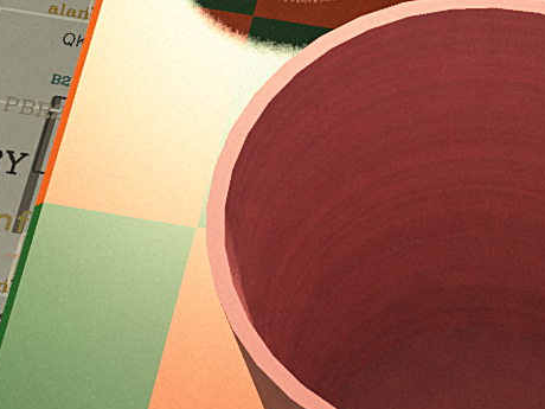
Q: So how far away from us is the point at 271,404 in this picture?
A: 56.9 cm
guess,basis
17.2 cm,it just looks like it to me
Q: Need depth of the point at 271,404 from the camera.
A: 56.9 cm
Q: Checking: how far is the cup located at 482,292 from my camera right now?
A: 64.5 cm
